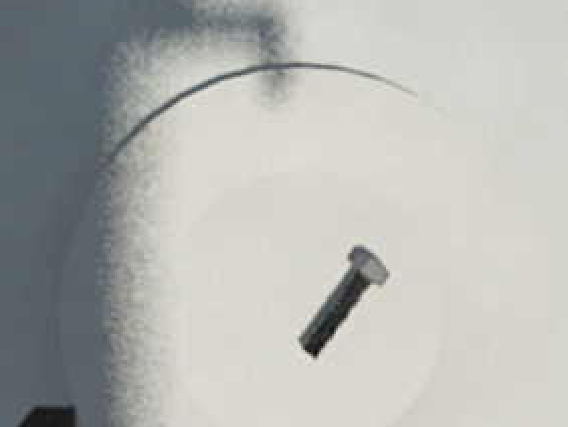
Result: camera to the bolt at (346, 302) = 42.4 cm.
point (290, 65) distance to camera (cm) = 44.3
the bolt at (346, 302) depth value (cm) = 42.4
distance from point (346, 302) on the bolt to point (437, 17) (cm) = 17.7
